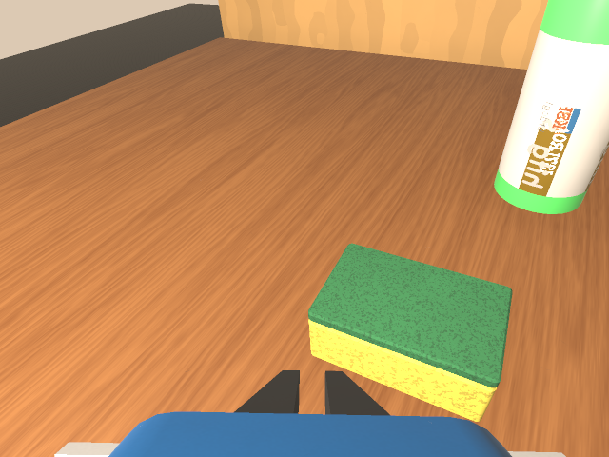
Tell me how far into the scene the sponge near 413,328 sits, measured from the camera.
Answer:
180 mm
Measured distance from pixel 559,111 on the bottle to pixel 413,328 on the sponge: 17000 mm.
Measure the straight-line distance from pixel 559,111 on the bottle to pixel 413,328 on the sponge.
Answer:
About 180 mm, going by the photo. Is 17000 mm a typo?
